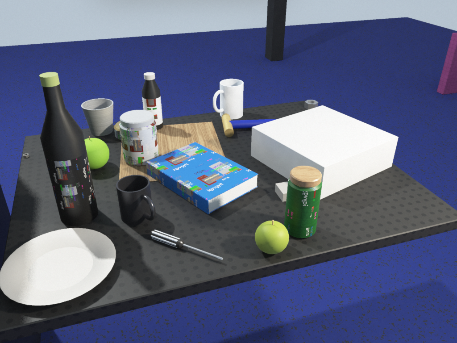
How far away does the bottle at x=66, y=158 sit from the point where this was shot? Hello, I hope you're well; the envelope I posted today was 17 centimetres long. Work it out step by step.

True size ≈ 30.5 cm
Opposite edges: (46, 72), (83, 224)
Apparent size = √((83 − 46)² + (224 − 72)²) = 156 px
Focal length ≈ 420 px
Distance from the camera = focal length × true size ÷ apparent size = 420 × 30.5 ÷ 156 = 82.1 cm
